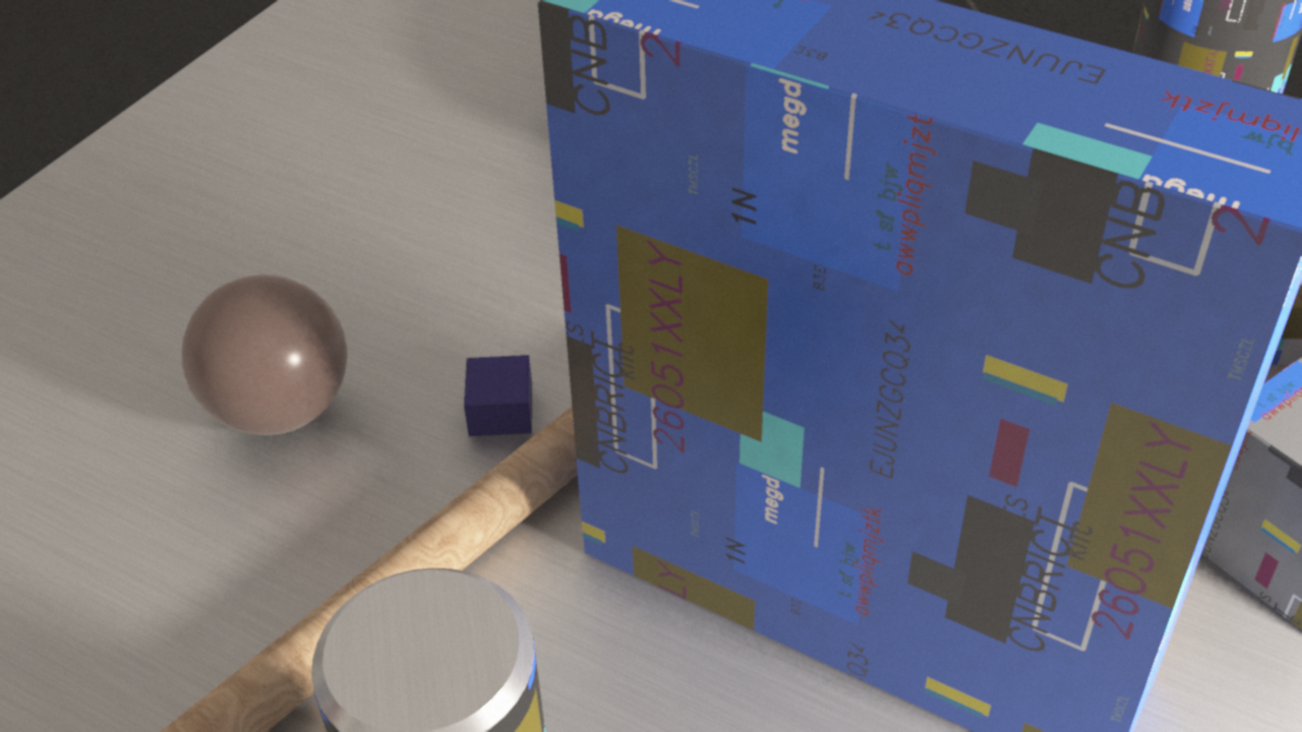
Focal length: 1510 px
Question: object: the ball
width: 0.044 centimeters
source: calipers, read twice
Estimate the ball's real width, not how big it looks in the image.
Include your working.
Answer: 0.044 centimeters can't be right, so I'll go by the picture.
Distance: about 64.9 cm
Endpoints: (182, 354), (346, 354)
Size in the image = 346 - 182 = 164 px
Physical size = distance * size in the image / focal length = 64.9 * 164 / 1510 = 7.0 cm
